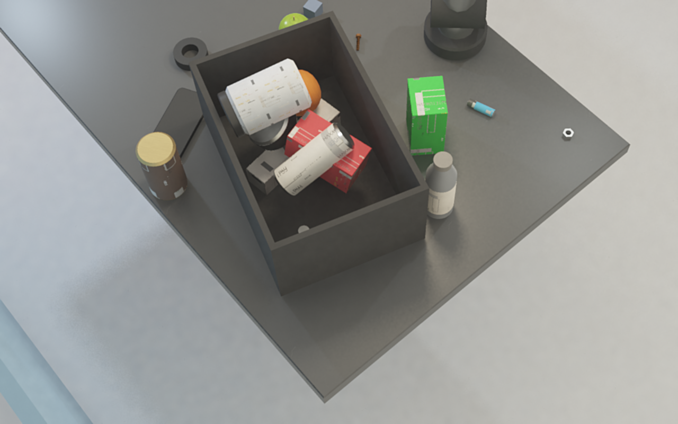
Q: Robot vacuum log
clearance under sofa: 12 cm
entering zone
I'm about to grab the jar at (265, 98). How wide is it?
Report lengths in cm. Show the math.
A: Distance from the camera ≈ 160.4 cm
Endpoints: (253, 74), (275, 122)
Apparent span = √((275 − 253)² + (122 − 74)²) = 53 px
Focal length ≈ 1000 px
Real span = distance from the camera × apparent span ÷ focal length = 160.4 × 53 ÷ 1000 = 8.5 cm
